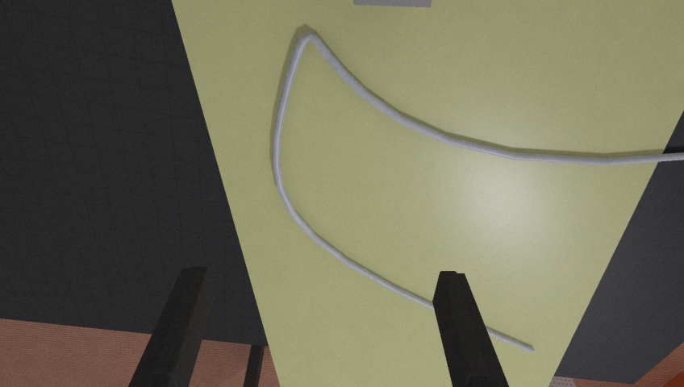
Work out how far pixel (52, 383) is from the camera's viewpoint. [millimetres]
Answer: 2145
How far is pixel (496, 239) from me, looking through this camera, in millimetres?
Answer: 295
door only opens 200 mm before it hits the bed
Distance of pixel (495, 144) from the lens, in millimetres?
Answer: 248
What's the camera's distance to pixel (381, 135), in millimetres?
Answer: 245
